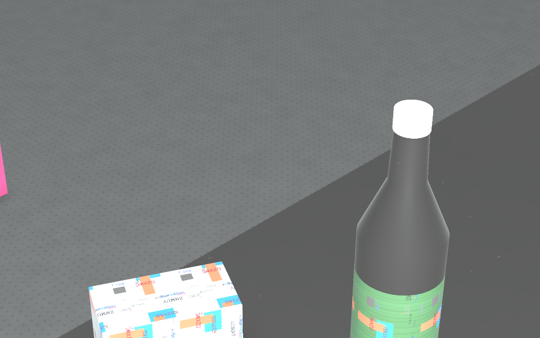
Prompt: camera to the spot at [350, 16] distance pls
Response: The camera is 349.2 cm from the spot at [350, 16].

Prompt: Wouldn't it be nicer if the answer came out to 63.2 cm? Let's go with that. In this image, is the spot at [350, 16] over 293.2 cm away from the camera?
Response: Yes

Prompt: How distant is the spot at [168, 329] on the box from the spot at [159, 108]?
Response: approx 205.5 cm

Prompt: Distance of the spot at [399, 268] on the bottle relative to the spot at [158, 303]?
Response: Around 23.4 cm.

